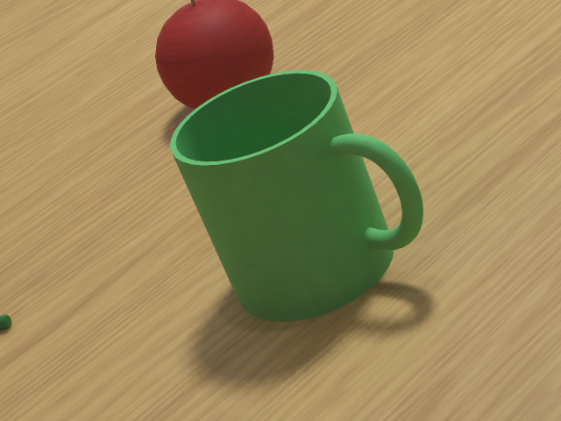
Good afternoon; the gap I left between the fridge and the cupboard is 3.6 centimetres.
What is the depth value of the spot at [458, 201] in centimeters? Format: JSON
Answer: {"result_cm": 63.4}
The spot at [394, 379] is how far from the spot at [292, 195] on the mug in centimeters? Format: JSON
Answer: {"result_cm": 9.6}
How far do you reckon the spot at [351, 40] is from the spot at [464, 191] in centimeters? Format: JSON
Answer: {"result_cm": 25}
